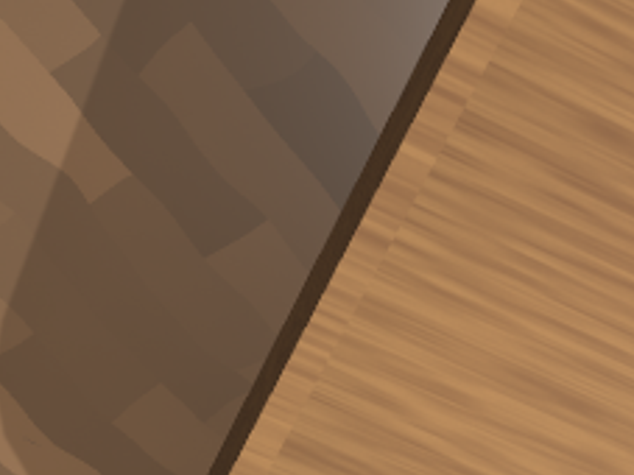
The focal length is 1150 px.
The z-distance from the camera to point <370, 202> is 6.4 inches.
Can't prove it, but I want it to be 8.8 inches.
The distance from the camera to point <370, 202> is 6.4 inches.
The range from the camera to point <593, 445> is 8.3 inches.
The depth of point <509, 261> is 7.7 inches.
